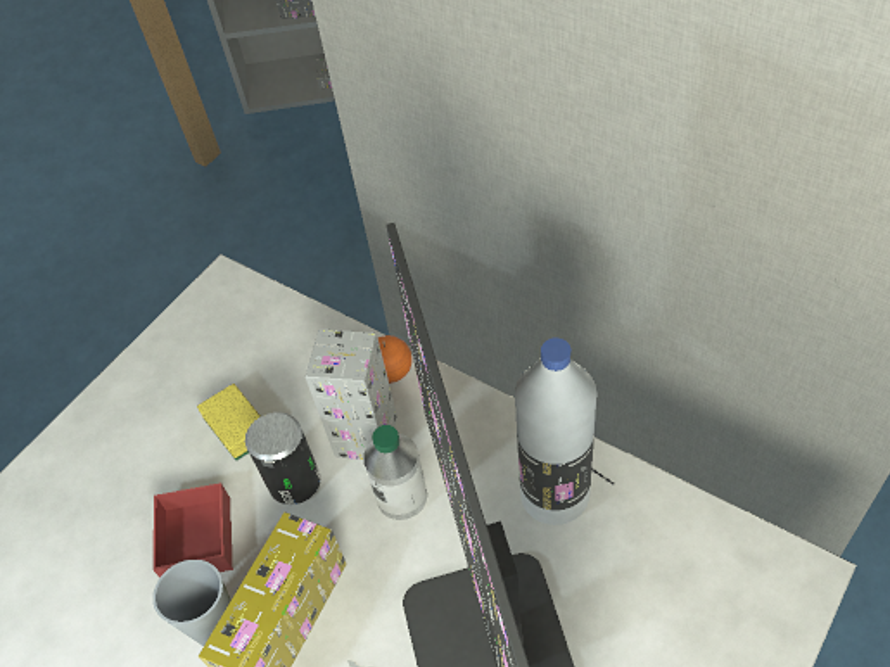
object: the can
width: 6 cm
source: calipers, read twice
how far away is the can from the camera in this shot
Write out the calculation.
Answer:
True size = 6.0 cm (from the question)
Edges: (258, 471), (307, 446)
Size in pixels = √((307 - 258)² + (471 - 446)²) = 55 px
Focal length ≈ 980 px
Depth = focal length × true size / size in pixels = 980 × 6.0 / 55 = 106.9 cm
